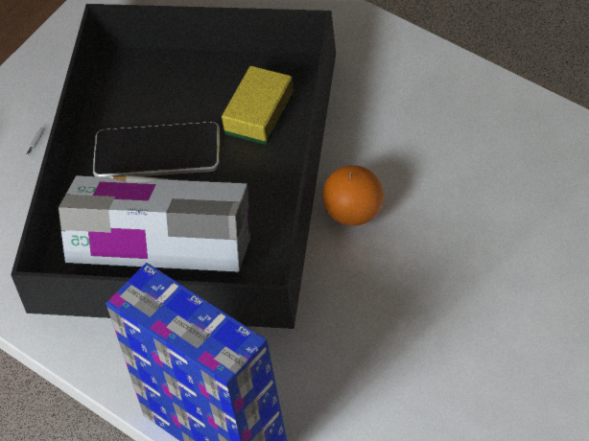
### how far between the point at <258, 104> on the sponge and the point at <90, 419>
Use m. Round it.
0.8 m.

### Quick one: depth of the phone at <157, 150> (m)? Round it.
1.9 m.

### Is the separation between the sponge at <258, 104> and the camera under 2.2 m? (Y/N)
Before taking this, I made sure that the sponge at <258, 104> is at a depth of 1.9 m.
Y.

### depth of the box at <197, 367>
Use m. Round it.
1.5 m.

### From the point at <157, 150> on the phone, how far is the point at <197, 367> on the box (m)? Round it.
0.5 m.

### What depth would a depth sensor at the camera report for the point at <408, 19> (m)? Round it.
2.9 m.

